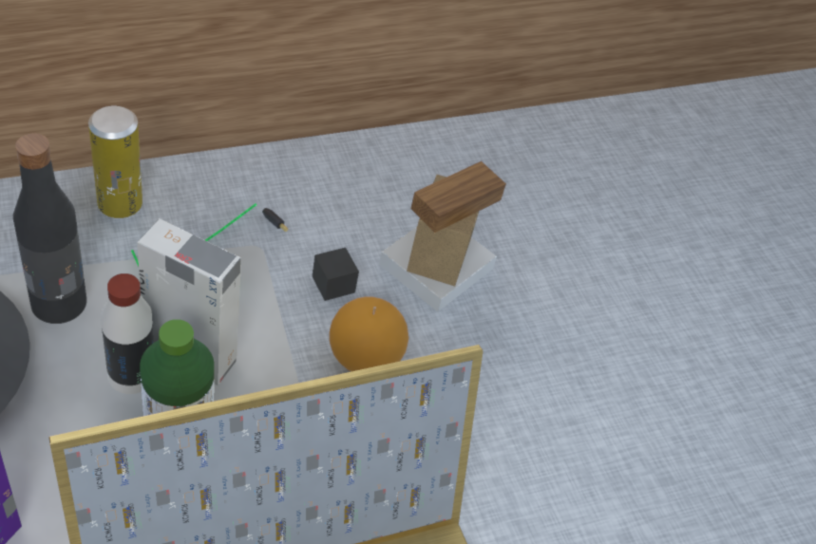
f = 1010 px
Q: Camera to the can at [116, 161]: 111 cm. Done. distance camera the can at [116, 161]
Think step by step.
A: Depth = 111.0 cm, as given
There's nothing to calculate: the depth is 111.0 cm.
